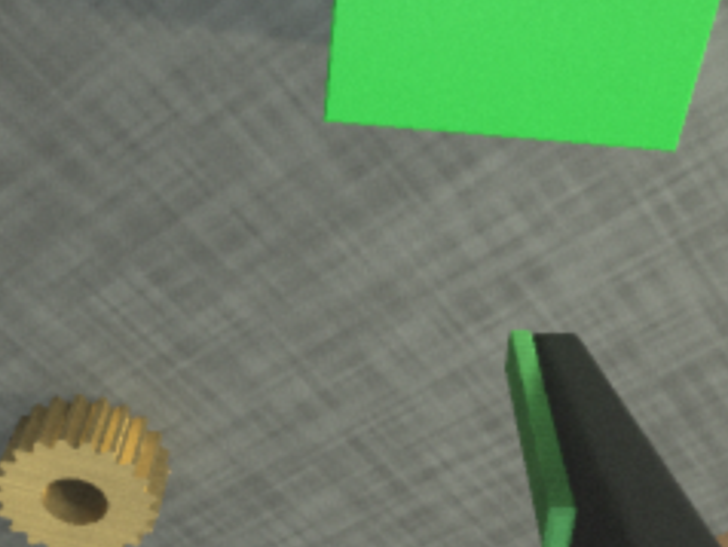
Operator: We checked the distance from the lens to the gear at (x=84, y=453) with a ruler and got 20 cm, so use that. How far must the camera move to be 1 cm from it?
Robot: 19 cm
